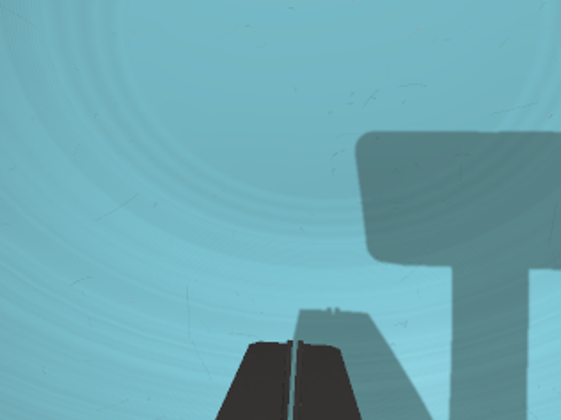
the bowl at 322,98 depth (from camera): 11 centimetres
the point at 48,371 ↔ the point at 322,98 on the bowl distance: 7.3 centimetres
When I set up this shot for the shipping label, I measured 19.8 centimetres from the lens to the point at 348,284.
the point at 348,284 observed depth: 19.8 centimetres
